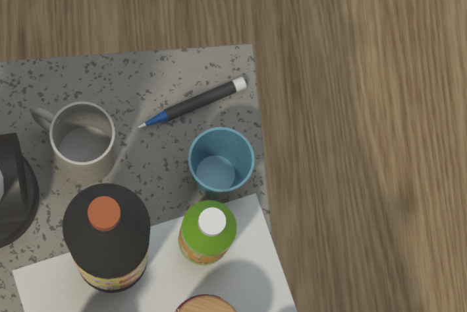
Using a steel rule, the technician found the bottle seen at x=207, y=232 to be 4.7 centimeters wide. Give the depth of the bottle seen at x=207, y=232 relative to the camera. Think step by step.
Physical size ≈ 4.7 cm (given)
Opposite edges: (182, 220), (231, 245)
Size in the image = sqrt((231 - 182)^2 + (245 - 220)^2) = 55 px
Focal length ≈ 970 px
Depth = focal length * physical size / size in the image = 970 * 4.7 / 55 = 82.9 cm
